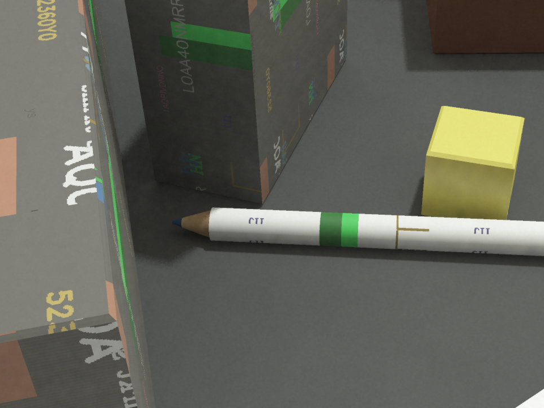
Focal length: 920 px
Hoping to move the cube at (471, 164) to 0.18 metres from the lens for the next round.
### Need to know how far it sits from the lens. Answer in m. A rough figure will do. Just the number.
0.21

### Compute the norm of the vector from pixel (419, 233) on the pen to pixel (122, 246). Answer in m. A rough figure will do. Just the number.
0.08

